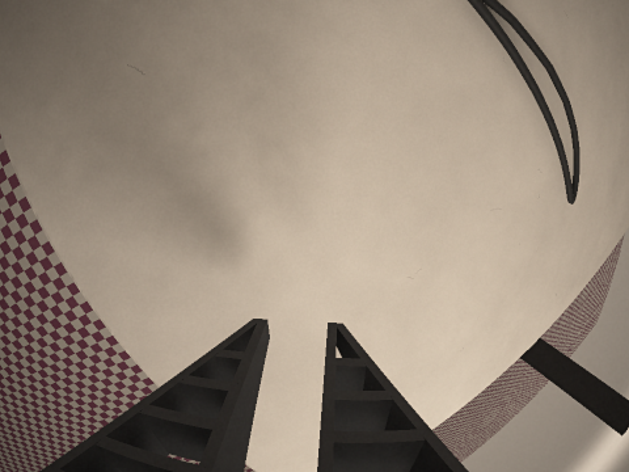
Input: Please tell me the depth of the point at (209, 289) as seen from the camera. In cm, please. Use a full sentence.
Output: Relative to the camera, the point at (209, 289) sits at a depth of 9.1 centimeters.
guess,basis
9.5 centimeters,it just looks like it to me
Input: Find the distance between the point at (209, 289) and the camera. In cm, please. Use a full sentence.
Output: The distance between the lens and the point at (209, 289) is 9.1 centimeters.
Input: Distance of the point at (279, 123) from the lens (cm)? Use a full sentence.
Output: Along the camera's viewing axis, the point at (279, 123) is 8.2 centimeters out.
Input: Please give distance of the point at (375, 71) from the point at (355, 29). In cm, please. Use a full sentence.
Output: In the real scene, the point at (375, 71) and the point at (355, 29) are separated by 1.4 centimeters, point to point.
